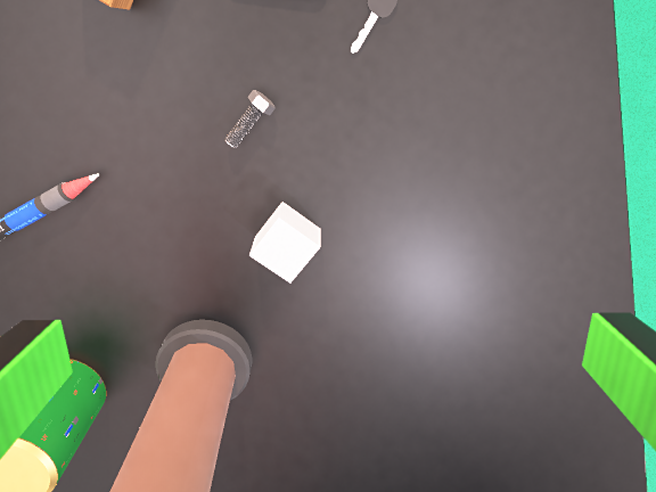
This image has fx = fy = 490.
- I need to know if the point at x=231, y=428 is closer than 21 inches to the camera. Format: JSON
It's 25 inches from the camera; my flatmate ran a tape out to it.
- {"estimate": false}
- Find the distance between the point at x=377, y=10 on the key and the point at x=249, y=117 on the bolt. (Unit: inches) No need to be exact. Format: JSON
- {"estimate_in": 6}
